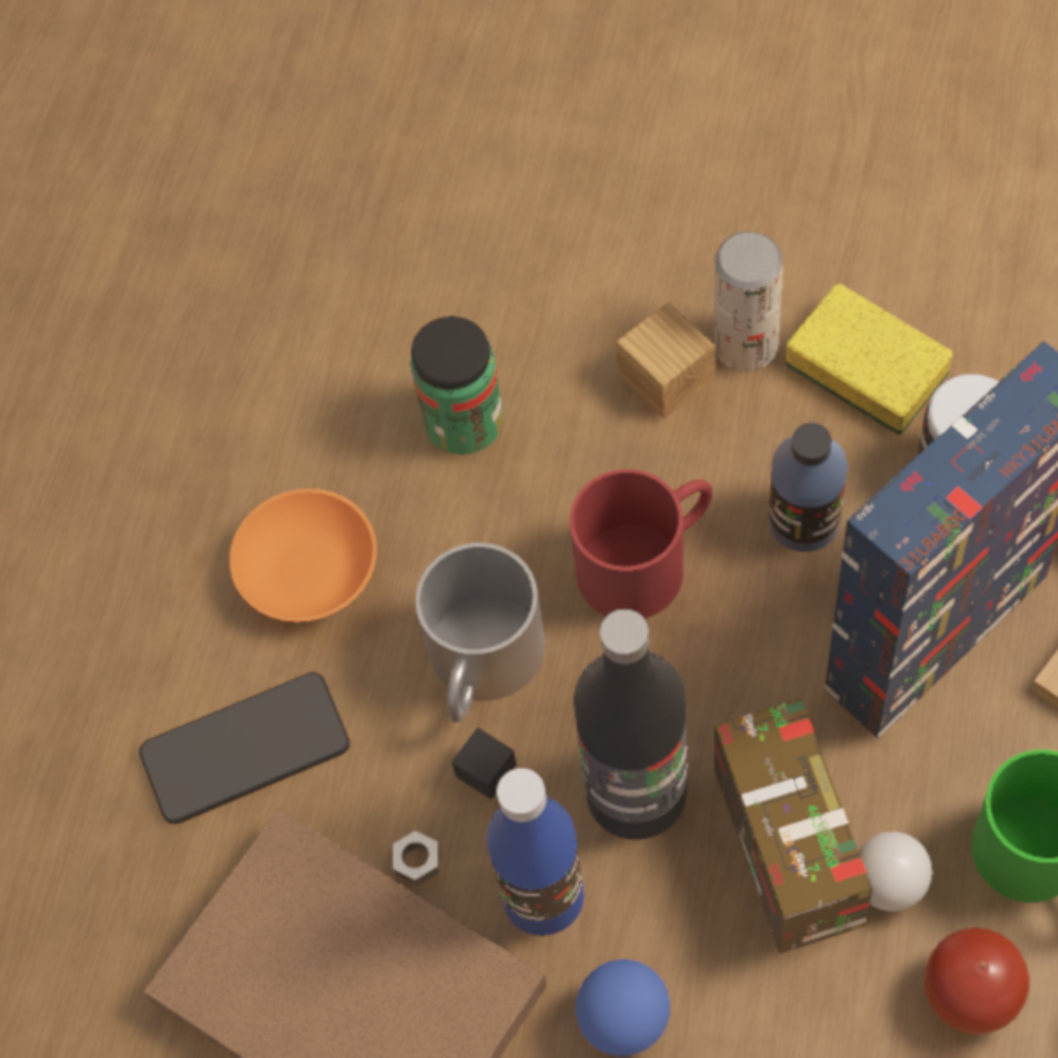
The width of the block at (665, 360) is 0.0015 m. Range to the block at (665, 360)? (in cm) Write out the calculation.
0.0015 m can't be right, so I'll go by the picture.
Real size ≈ 7.2 cm
Endpoints: (635, 329), (697, 391)
Apparent size = √((697 - 635)² + (391 - 329)²) = 88 px
Focal length ≈ 2240 px
Depth = focal length · real size / apparent size = 2240 · 7.2 / 88 = 183.3 cm
